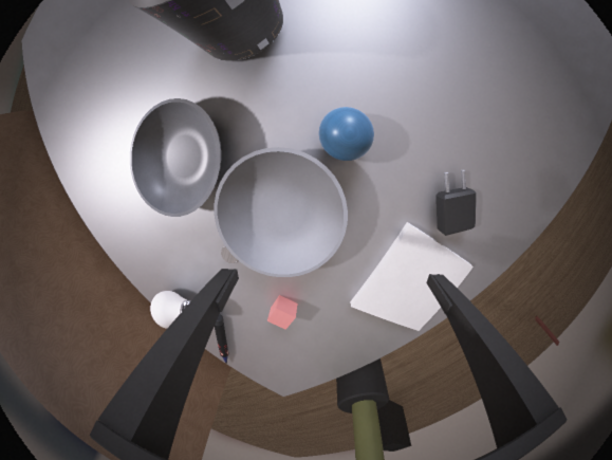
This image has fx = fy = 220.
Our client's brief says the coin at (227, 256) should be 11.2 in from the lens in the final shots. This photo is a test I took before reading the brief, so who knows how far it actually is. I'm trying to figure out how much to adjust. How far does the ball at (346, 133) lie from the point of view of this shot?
Around 5.1 in

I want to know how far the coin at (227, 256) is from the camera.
Around 8.3 in

